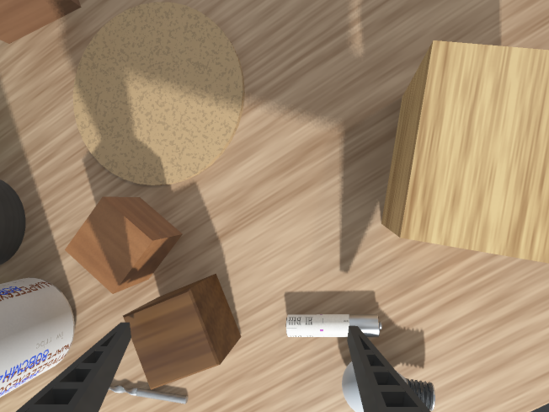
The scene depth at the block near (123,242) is 17.5 cm.
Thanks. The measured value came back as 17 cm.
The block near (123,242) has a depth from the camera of 17 cm.
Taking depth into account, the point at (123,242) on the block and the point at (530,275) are 18.2 cm apart.
